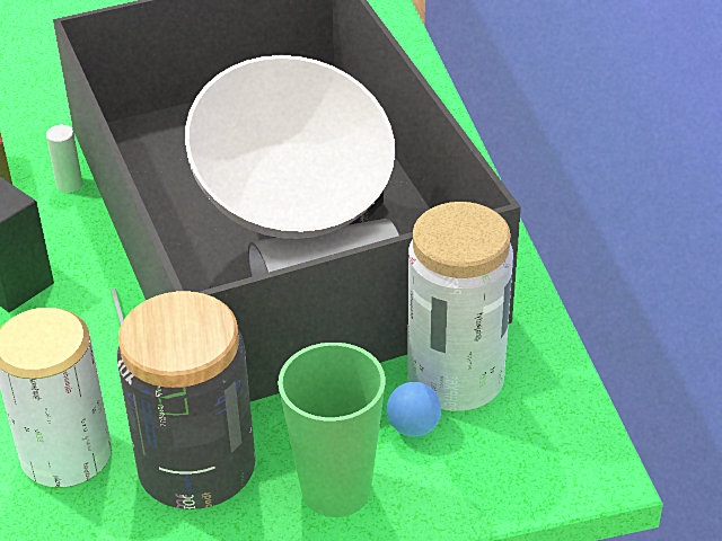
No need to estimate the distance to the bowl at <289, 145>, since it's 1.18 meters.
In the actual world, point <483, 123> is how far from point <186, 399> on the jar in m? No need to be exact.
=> roughly 1.39 meters
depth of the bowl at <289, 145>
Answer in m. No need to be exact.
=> 1.18 meters
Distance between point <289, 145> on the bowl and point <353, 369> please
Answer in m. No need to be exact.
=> roughly 0.26 meters
